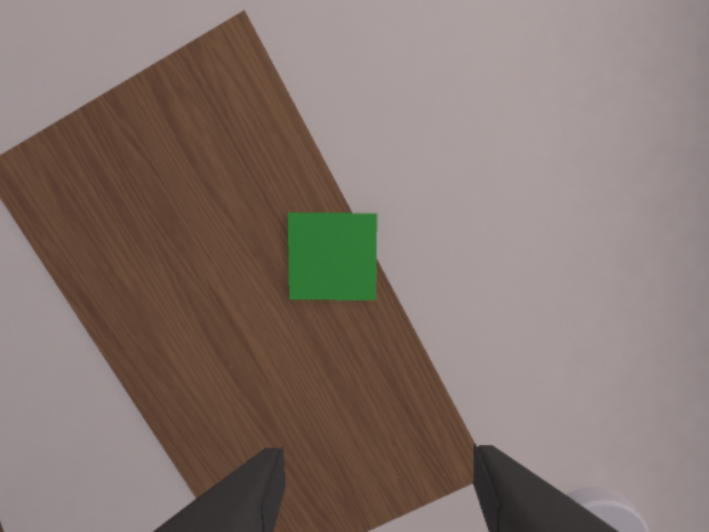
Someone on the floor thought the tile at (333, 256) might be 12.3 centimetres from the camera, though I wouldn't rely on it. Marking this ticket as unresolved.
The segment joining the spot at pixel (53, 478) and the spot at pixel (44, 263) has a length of 21.1 centimetres.
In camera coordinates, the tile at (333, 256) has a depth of 42.4 centimetres.
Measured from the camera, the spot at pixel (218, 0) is 39.4 centimetres away.
